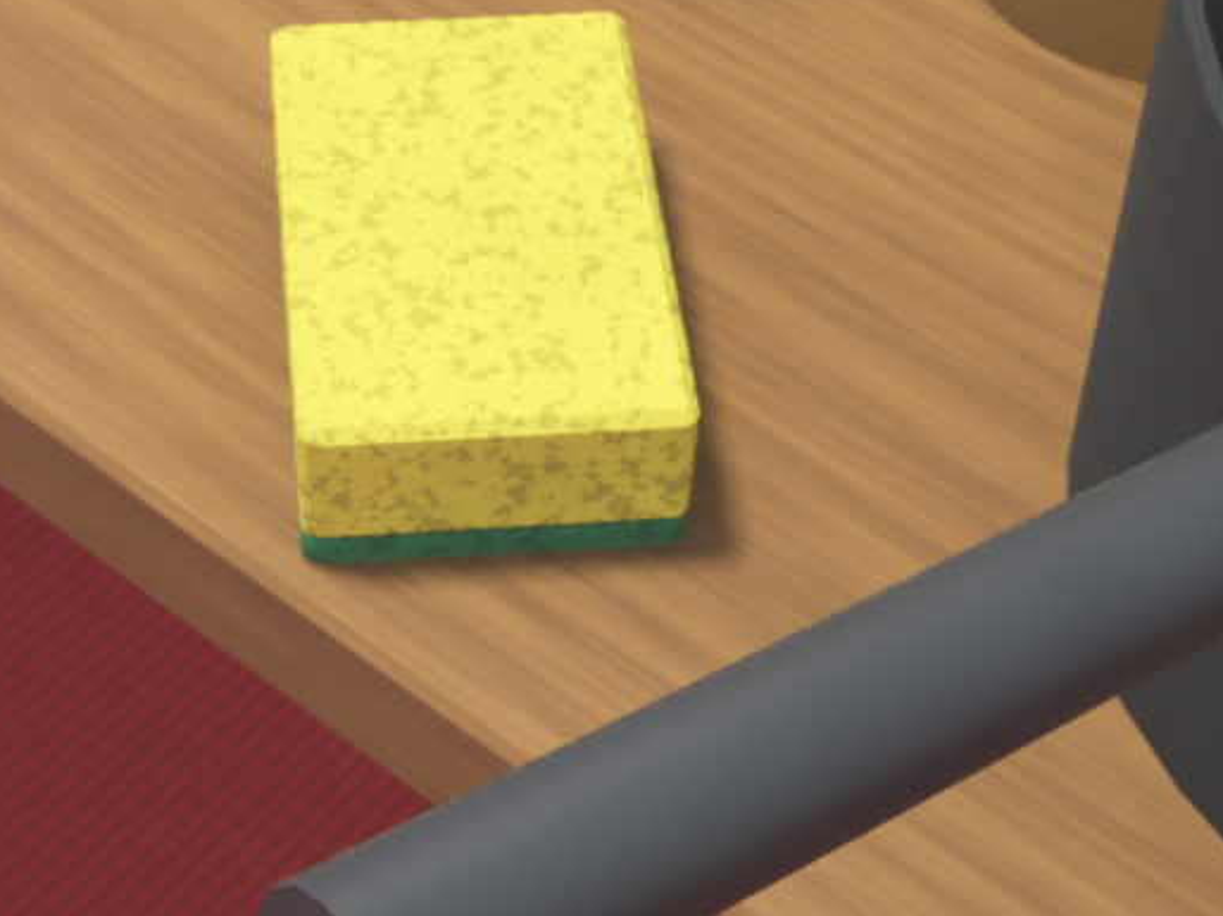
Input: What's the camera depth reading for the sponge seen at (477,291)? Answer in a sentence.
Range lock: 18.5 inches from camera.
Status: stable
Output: Seen from the camera, the sponge seen at (477,291) lies at a depth of 18.5 inches.
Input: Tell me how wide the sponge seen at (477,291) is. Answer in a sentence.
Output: In reality, the sponge seen at (477,291) is 2.4 inches wide.
